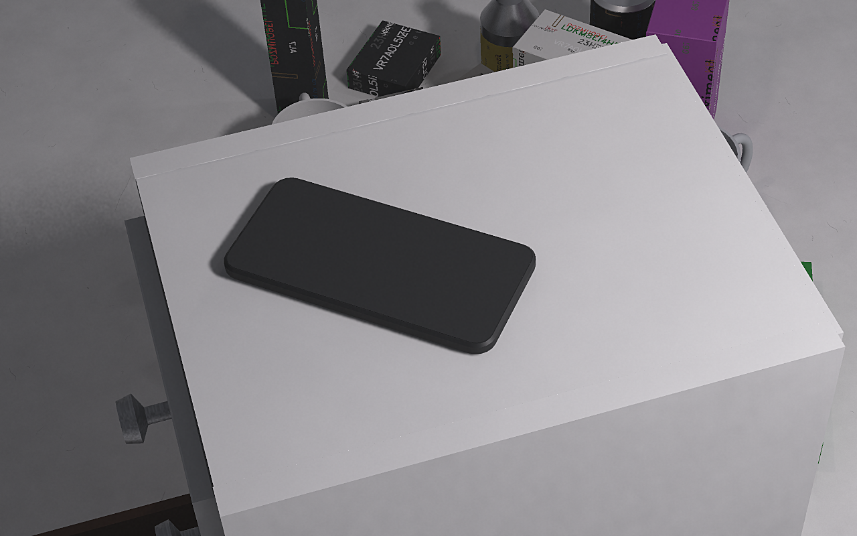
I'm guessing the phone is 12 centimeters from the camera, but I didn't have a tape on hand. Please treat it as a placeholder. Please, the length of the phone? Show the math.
Distance ≈ 85.4 cm
Edge pixels: (249, 220), (515, 304)
Span in pixels = √((515 - 249)² + (304 - 220)²) = 279 px
Focal length ≈ 1630 px
Actual span = distance · span in pixels / focal length = 85.4 · 279 / 1630 = 14.6 cm
